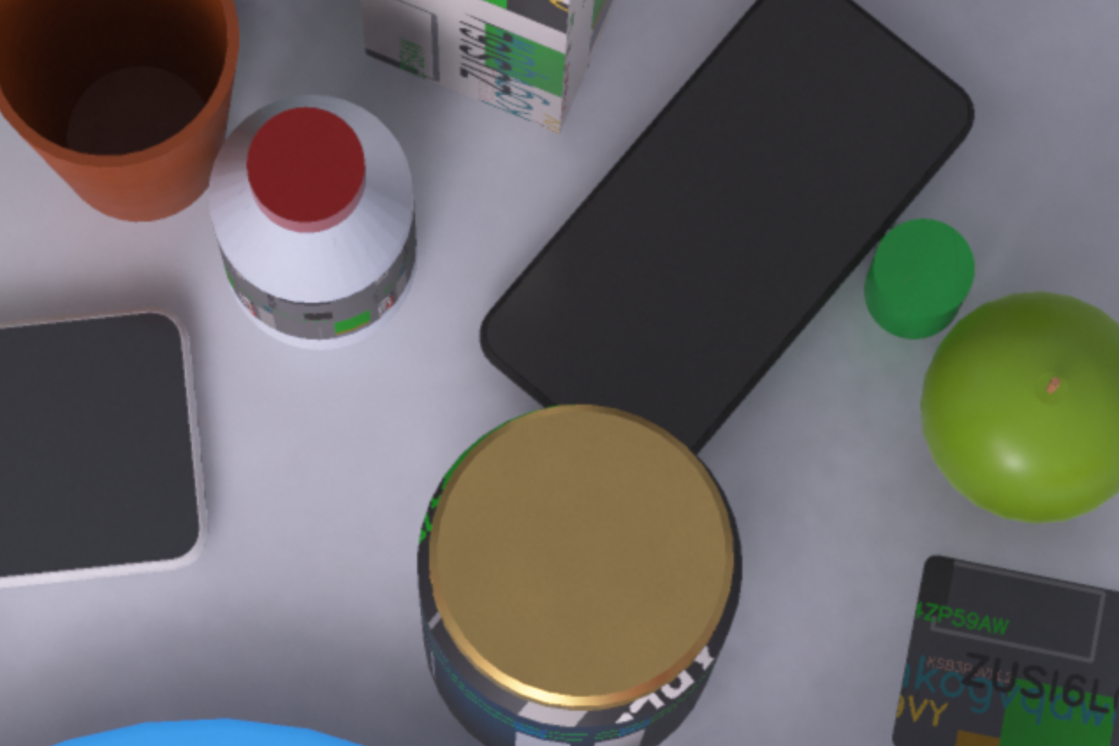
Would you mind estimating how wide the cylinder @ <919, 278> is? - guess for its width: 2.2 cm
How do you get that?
Depth ≈ 123.0 cm
Opposite edges: (872, 259), (965, 298)
Apparent size = √((965 - 872)² + (298 - 259)²) = 101 px
Focal length ≈ 4610 px
Physical size = depth × apparent size / focal length = 123.0 × 101 / 4610 = 2.7 cm
